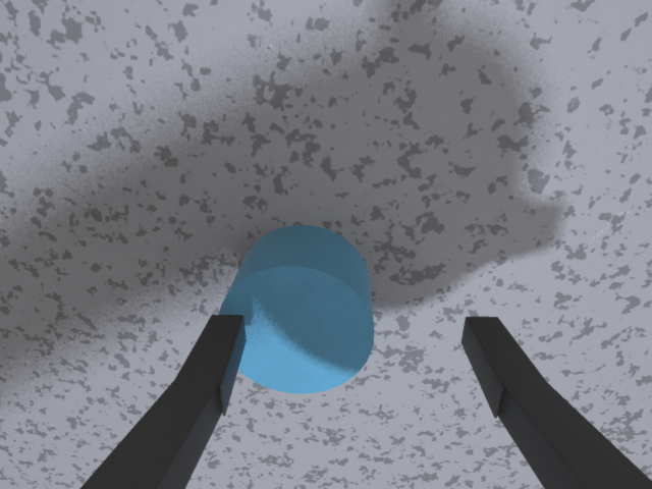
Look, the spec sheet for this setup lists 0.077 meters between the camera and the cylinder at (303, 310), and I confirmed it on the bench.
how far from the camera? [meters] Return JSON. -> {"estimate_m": 0.077}
